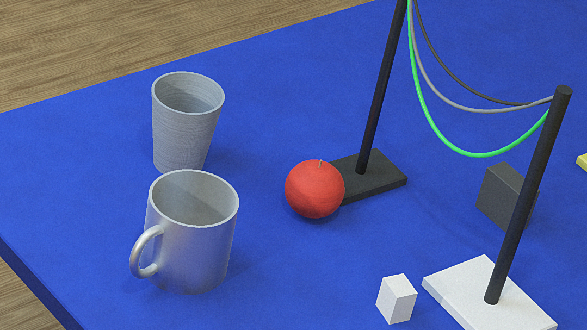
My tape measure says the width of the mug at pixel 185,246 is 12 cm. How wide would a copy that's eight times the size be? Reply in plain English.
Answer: Going by the figure you gave, it's 96 cm.
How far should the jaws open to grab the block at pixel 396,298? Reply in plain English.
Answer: 5 cm
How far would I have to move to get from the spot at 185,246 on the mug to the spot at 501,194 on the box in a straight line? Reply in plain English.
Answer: 54 cm
